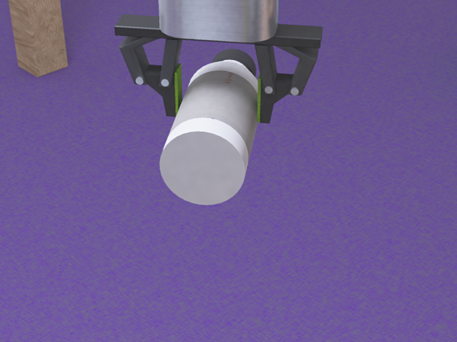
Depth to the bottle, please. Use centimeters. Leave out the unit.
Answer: 50.4
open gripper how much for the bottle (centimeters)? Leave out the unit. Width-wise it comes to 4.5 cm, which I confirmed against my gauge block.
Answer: 4.5
